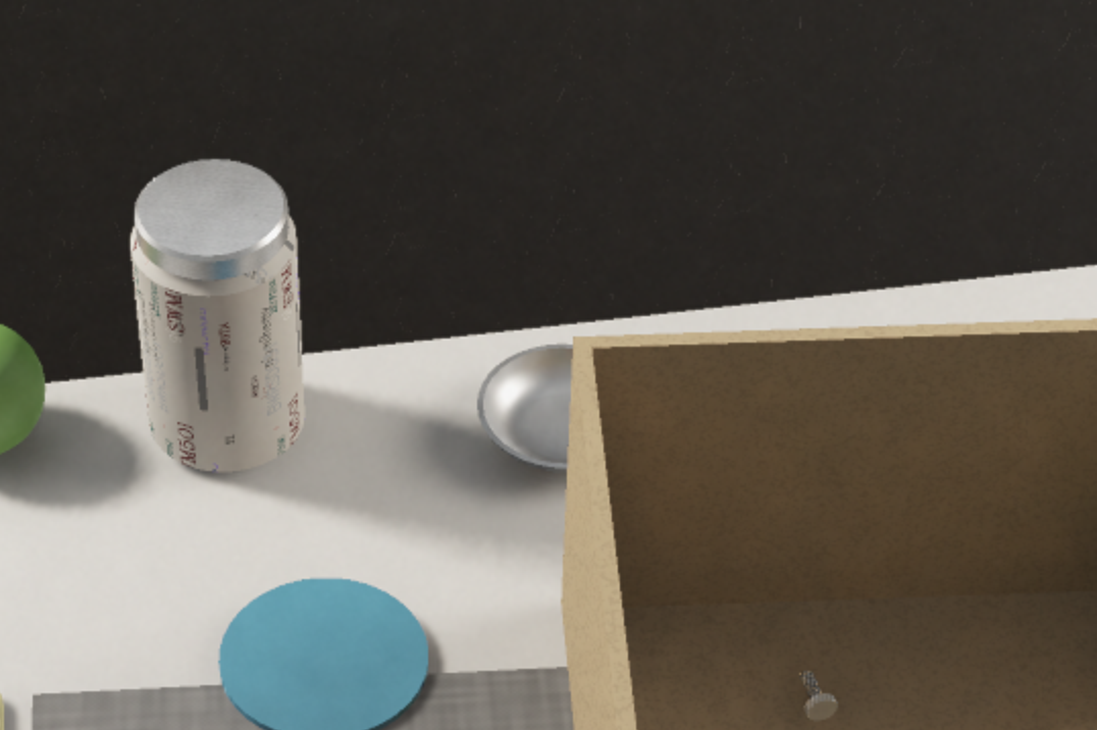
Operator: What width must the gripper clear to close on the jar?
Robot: 7 centimetres
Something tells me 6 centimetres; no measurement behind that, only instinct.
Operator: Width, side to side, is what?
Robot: 7 centimetres
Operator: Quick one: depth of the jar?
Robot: 135 centimetres
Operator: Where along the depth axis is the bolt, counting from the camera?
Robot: 131 centimetres
